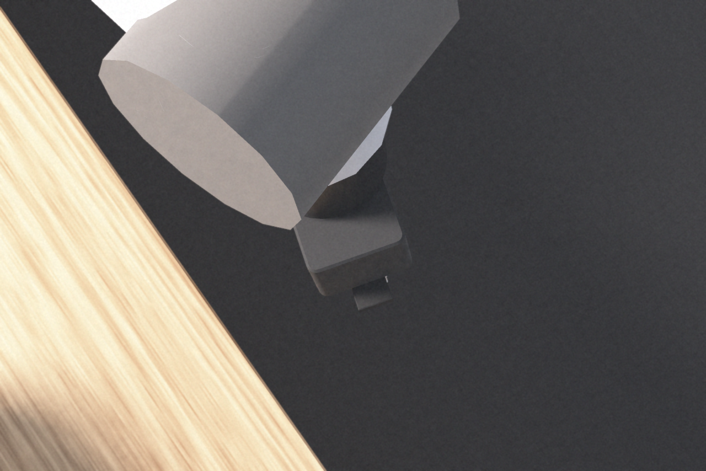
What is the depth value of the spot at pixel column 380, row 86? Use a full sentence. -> The camera depth at the spot at pixel column 380, row 86 is 63.1 centimeters.
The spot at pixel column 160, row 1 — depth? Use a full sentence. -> The spot at pixel column 160, row 1 is at a depth of 62.1 centimeters.
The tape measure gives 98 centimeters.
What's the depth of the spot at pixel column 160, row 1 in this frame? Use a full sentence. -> The depth of the spot at pixel column 160, row 1 is 98 centimeters.
